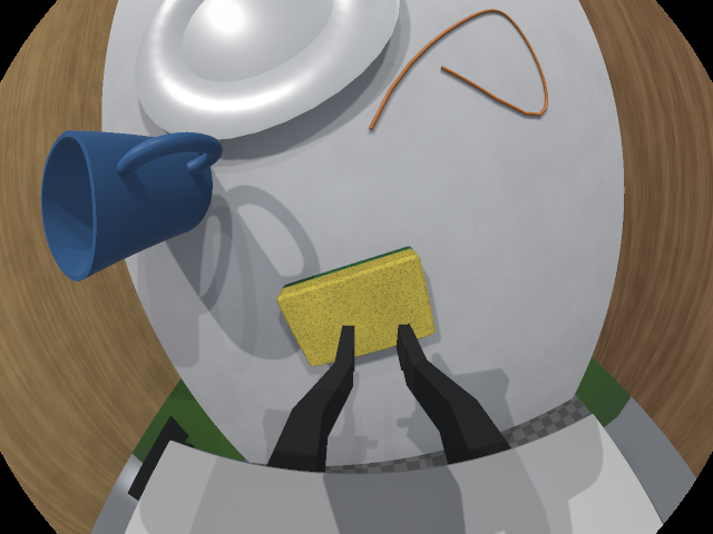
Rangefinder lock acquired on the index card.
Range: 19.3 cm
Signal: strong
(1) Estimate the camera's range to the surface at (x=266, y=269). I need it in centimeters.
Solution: 18.4 cm.
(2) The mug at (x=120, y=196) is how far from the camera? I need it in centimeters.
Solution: 7.4 cm.
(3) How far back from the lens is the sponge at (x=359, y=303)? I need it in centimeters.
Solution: 16.7 cm.
